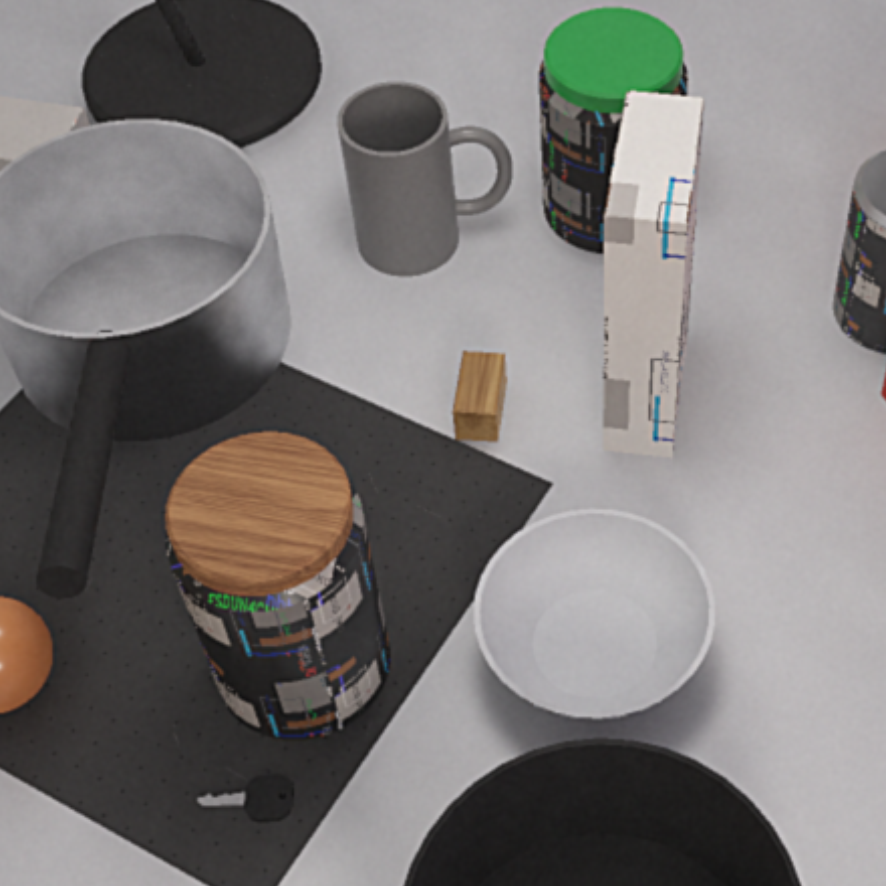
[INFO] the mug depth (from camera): 37.2 inches
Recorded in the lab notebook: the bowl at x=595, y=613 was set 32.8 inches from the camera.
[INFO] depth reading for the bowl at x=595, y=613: 32.8 inches
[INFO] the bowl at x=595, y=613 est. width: 4.7 inches
